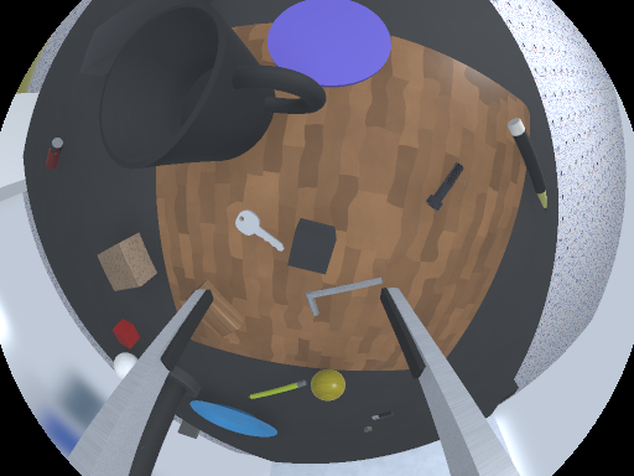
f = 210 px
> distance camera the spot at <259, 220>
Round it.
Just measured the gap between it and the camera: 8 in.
8 in
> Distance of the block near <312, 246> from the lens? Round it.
7 in
